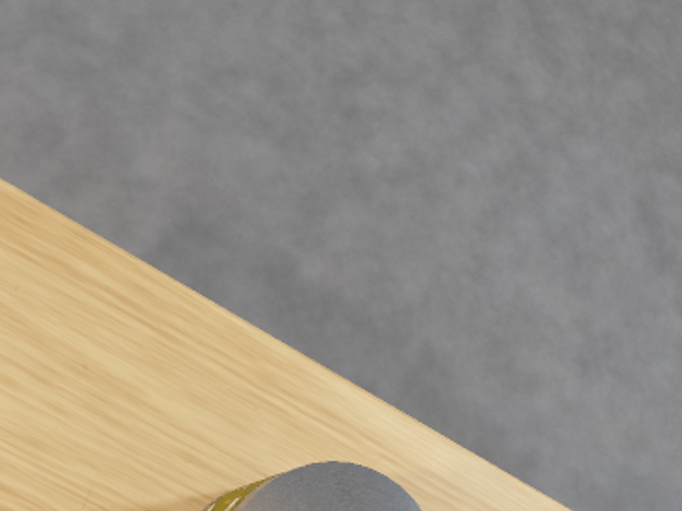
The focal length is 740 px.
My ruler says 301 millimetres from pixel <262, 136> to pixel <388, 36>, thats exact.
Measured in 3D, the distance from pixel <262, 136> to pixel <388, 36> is 301 millimetres.
